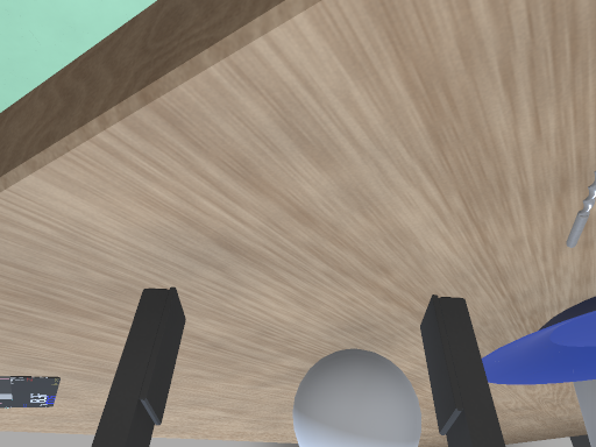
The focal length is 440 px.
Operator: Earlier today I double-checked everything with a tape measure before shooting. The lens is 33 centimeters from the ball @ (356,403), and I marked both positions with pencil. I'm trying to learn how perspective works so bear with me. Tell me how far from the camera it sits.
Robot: 33 centimeters
